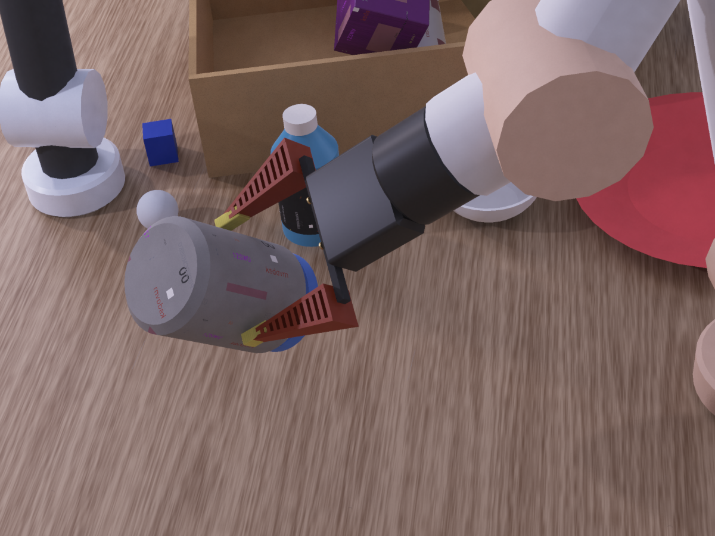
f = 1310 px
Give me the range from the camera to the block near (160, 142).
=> Around 132.7 cm
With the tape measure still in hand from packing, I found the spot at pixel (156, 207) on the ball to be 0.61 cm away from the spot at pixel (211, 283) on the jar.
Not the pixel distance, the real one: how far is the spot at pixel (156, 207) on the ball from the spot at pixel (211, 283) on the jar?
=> Roughly 40.9 cm. The 0.61 cm figure must have the wrong number or unit.
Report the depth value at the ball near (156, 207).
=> Around 124 cm
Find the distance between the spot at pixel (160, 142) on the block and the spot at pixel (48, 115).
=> Around 13.7 cm
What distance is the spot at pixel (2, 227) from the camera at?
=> Around 129.3 cm
